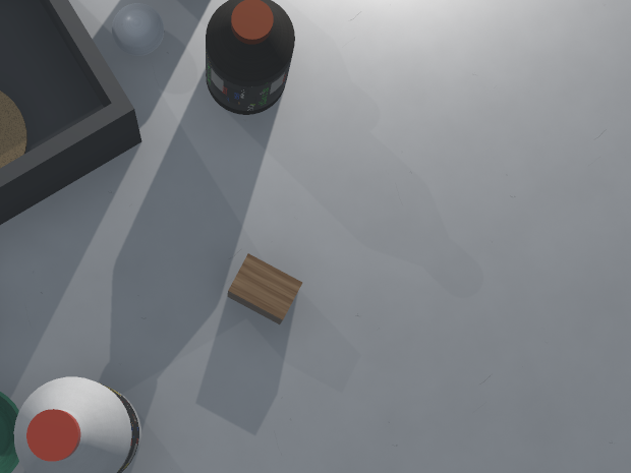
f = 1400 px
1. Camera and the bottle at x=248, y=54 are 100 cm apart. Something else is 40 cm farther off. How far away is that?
That would be 140 cm.
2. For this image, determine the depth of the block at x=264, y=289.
The camera depth at the block at x=264, y=289 is 106.2 cm.
